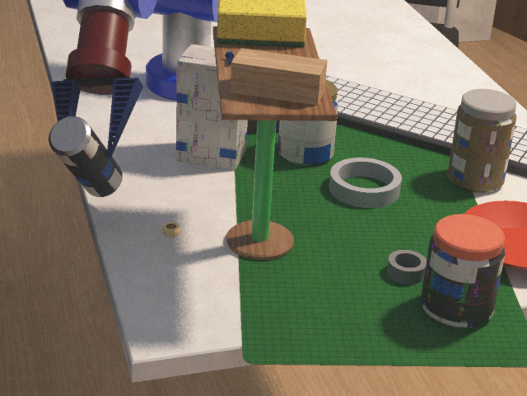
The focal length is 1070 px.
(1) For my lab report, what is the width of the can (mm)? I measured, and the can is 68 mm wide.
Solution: 68mm wide.
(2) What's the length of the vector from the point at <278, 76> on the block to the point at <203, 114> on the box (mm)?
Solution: Straight line: 466mm.
